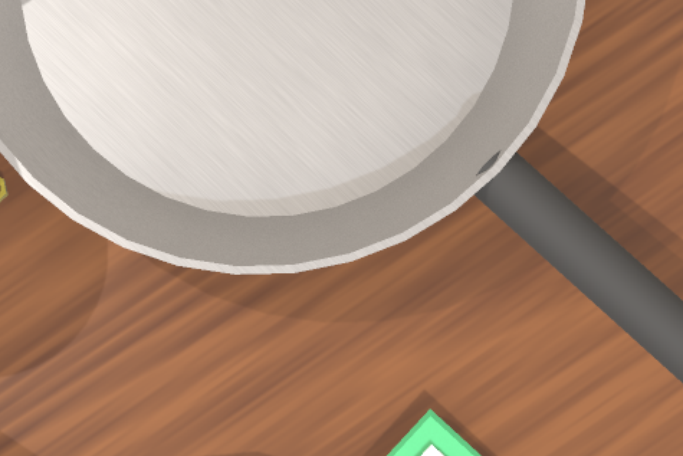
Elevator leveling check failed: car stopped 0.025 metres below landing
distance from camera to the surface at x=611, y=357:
1.22 metres.
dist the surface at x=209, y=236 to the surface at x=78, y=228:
0.06 metres.
